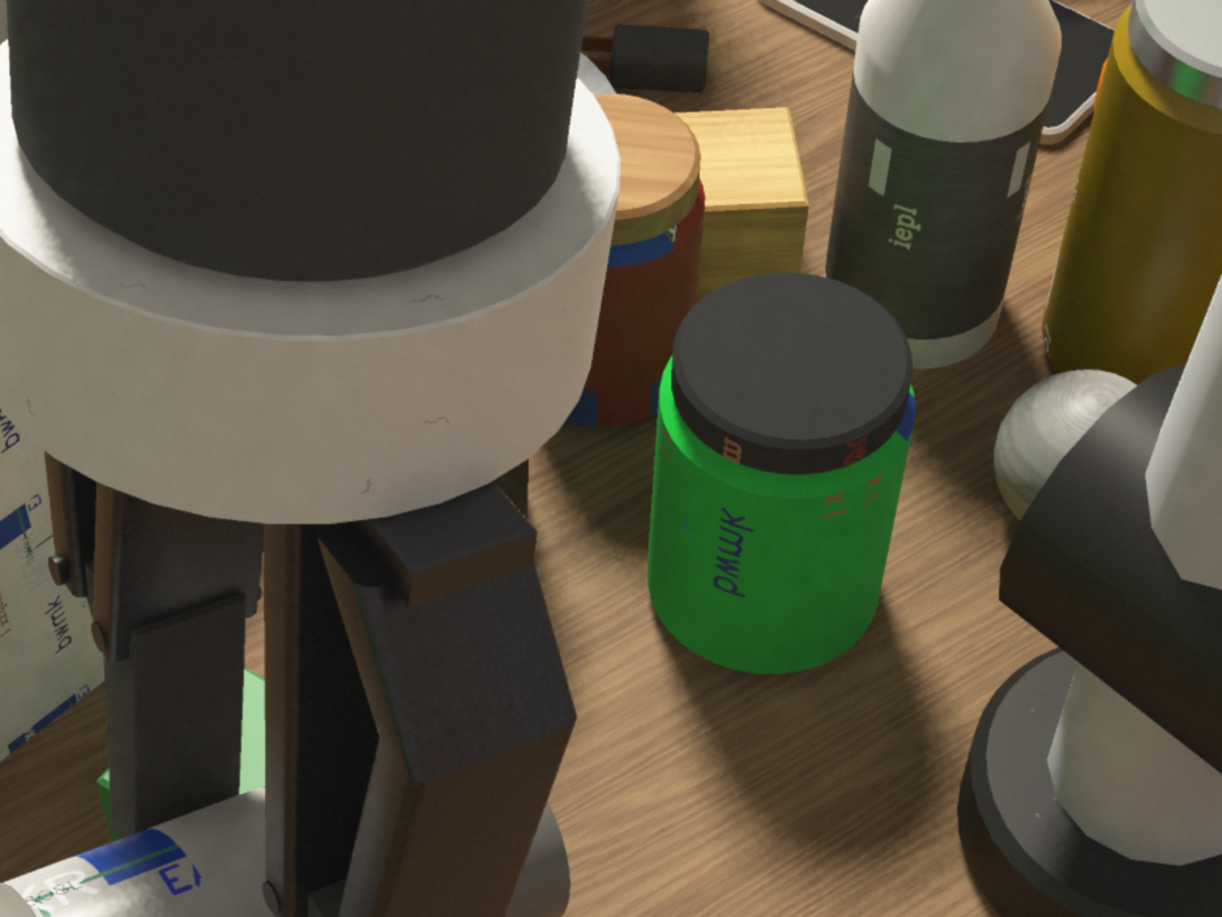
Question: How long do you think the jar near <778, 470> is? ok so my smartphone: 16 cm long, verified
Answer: The longest visible dimension of the jar near <778, 470> is 12.7 cm.

